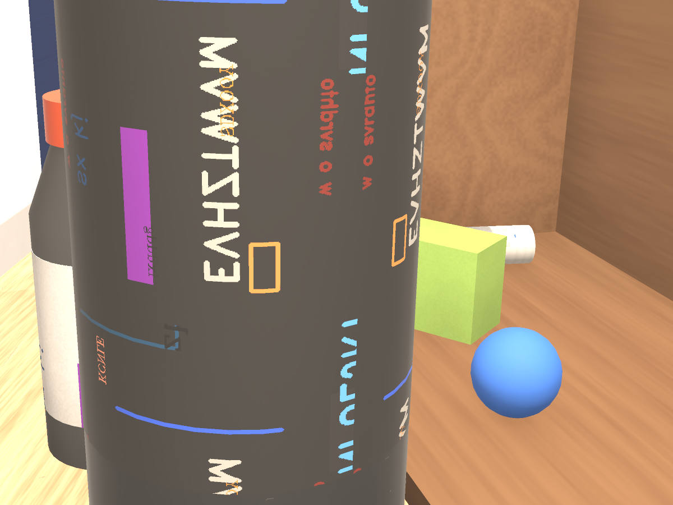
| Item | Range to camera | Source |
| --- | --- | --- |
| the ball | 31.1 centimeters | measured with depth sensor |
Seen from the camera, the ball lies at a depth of 31.1 centimeters.
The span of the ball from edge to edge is 2.9 centimeters.
